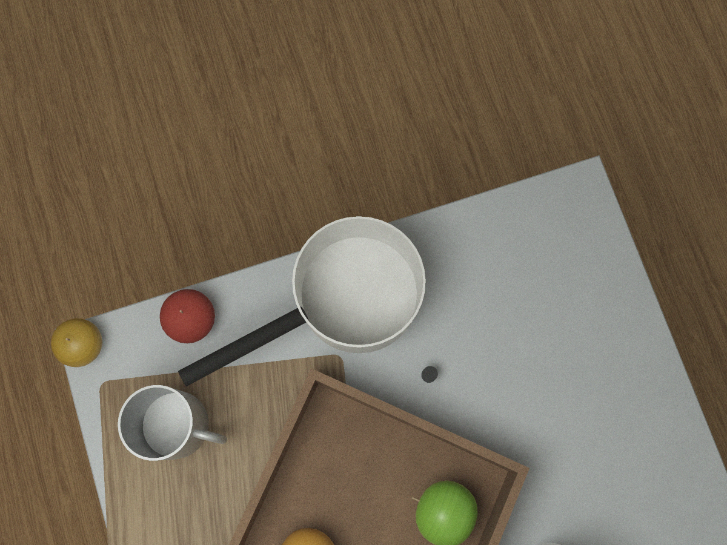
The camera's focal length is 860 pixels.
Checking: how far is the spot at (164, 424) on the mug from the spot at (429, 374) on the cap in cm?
36.1 centimeters
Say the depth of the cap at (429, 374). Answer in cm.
114.1 centimeters
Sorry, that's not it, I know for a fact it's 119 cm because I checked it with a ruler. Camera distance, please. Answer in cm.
119 centimeters
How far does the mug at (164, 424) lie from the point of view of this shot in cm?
119.5 centimeters
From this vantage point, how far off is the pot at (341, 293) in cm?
123.2 centimeters
